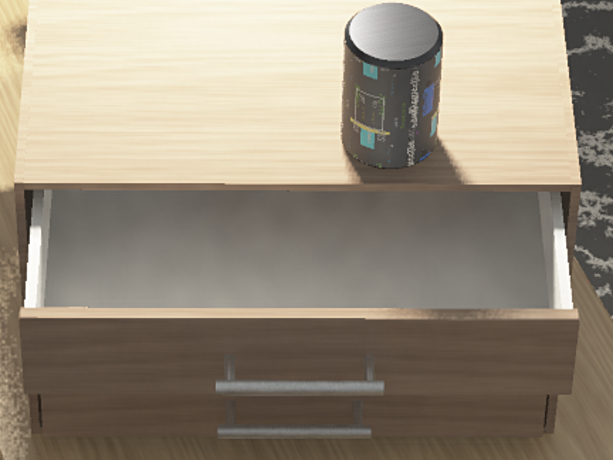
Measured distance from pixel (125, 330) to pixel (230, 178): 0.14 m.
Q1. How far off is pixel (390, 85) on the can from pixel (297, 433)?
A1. 0.29 m

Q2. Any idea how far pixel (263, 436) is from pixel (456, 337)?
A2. I get 0.23 m.

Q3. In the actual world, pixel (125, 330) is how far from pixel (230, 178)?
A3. Using the given value, 0.14 m.

